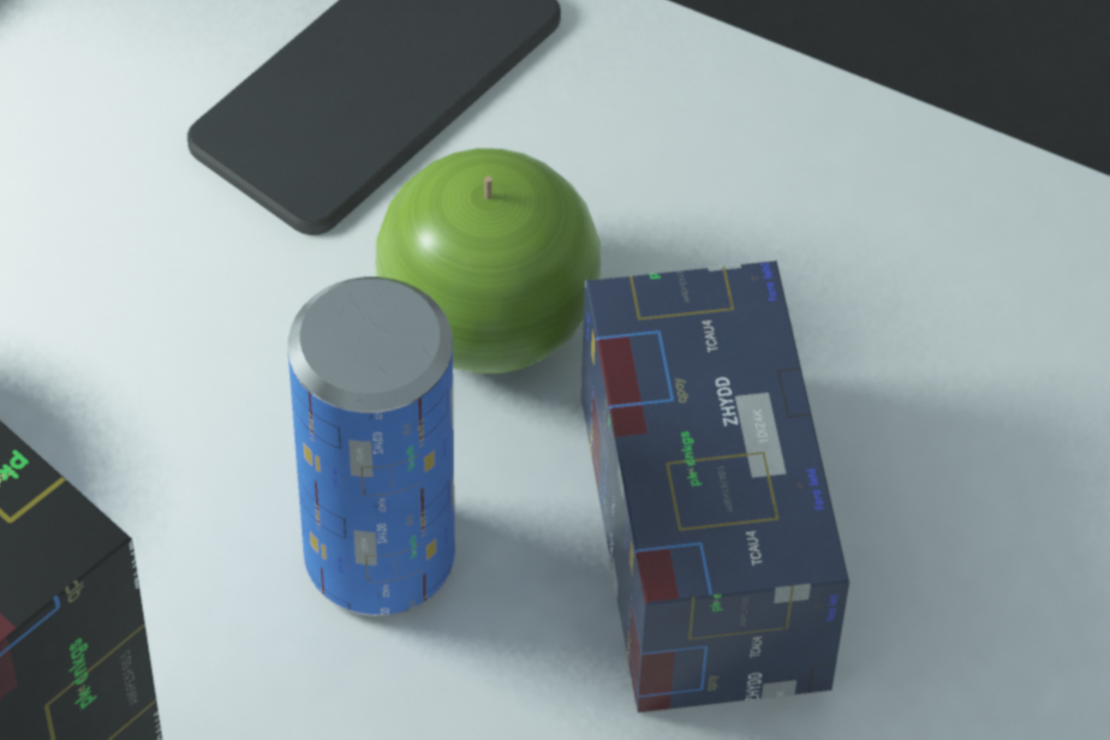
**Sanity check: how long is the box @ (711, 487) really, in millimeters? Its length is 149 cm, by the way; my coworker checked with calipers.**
Roughly 149 mm. The 149 cm figure must have the wrong number or unit.

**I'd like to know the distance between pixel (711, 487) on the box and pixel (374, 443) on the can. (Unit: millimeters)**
118 mm

